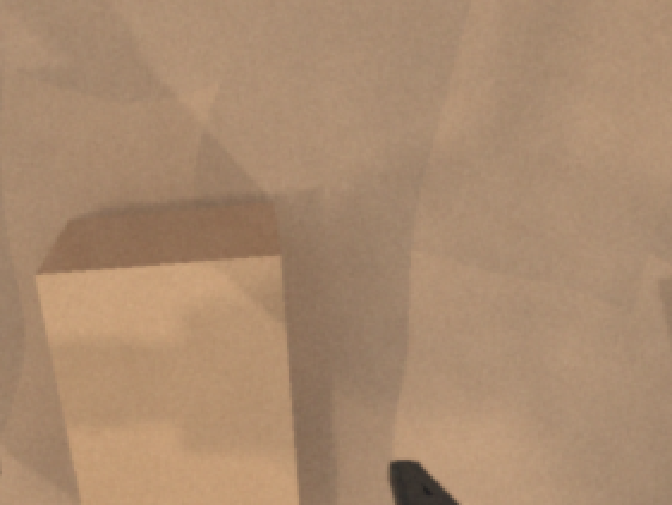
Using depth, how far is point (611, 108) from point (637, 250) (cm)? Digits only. 3.8
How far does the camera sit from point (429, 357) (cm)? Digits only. 22.2
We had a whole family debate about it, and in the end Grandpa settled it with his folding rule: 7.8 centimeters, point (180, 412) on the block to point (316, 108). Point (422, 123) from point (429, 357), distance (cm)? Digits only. 6.4
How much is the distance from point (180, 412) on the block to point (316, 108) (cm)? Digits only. 7.8
